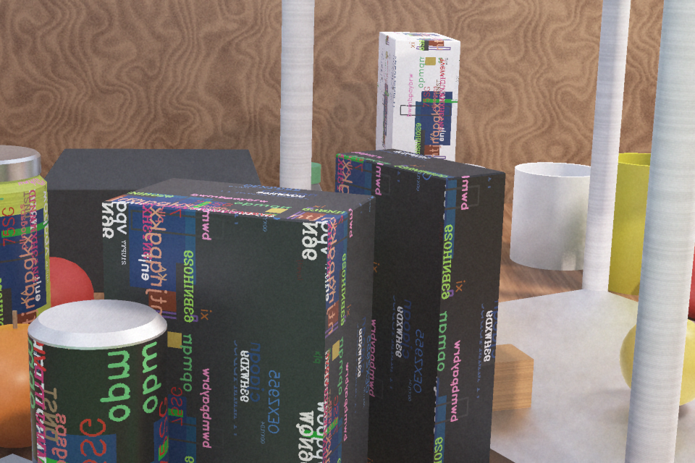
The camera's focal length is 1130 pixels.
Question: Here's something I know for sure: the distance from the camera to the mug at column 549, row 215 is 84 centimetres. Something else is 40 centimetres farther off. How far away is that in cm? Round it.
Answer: 124 centimetres

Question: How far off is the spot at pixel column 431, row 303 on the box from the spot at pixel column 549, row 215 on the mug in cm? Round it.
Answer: 42 centimetres

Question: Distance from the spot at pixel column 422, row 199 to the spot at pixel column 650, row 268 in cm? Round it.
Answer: 9 centimetres

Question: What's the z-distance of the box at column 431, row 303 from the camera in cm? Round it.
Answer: 44 centimetres

